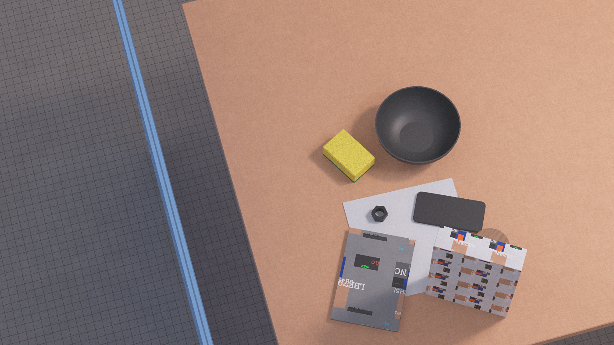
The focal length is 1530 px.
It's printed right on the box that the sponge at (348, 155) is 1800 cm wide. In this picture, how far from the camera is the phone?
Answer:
approx. 347 cm
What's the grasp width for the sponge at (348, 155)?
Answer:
I think there's been a mix-up: it looks like 8 cm, not 1800 cm.
